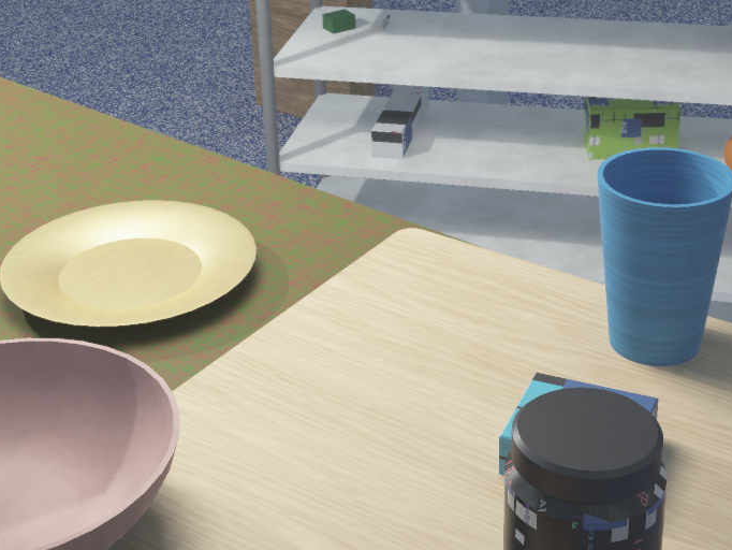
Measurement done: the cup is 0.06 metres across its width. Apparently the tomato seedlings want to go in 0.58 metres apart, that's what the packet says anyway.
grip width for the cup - 0.06 metres.
